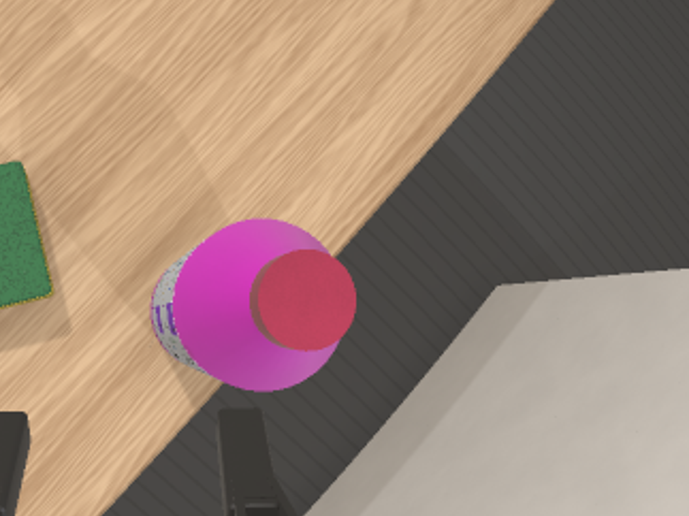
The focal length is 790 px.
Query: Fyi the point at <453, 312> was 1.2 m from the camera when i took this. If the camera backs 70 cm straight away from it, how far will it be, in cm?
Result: 190 cm
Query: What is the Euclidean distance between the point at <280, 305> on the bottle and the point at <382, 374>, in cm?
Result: 95.2 cm
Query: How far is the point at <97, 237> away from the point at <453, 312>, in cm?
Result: 87 cm
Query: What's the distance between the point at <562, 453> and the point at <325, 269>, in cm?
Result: 59.6 cm
